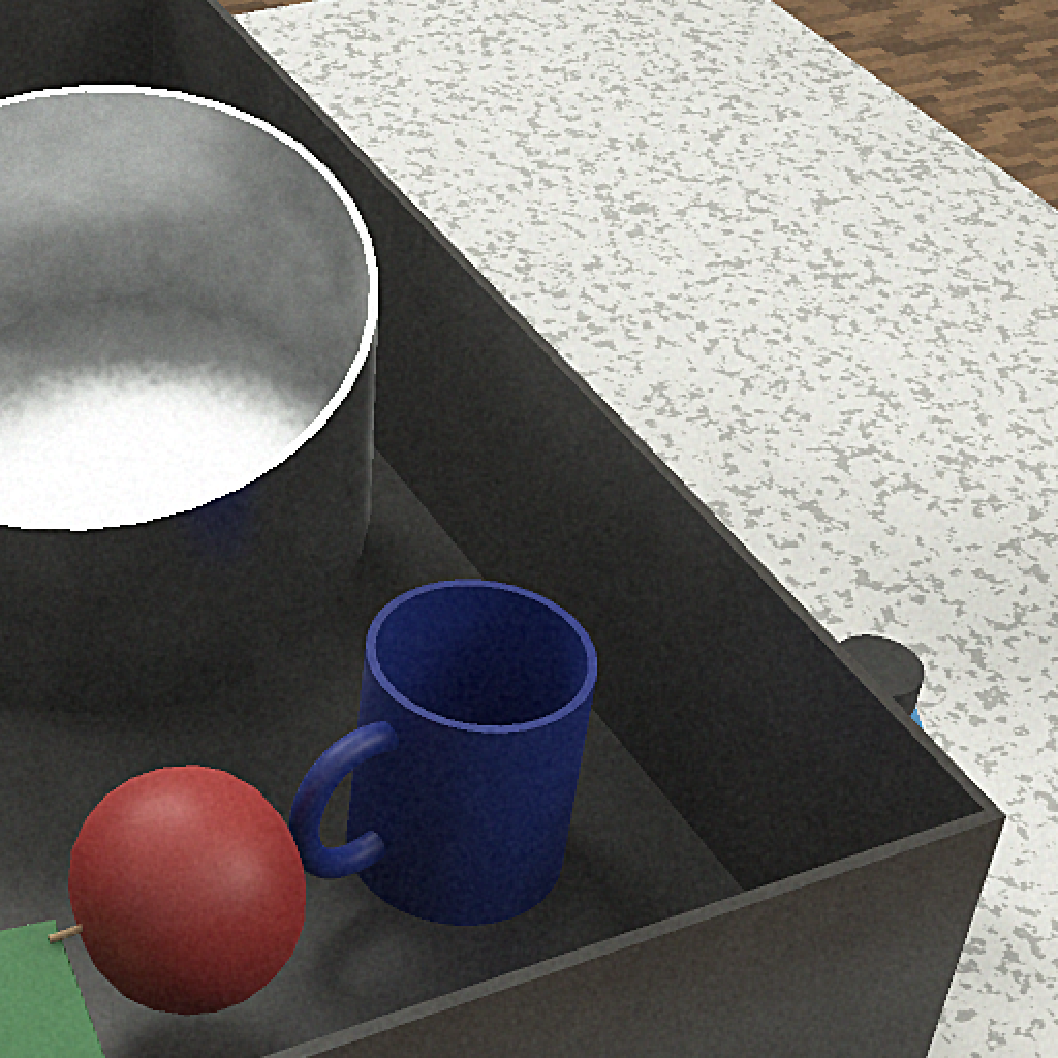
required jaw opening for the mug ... 0.075 m
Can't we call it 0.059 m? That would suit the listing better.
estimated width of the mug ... 0.075 m
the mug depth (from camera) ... 0.786 m
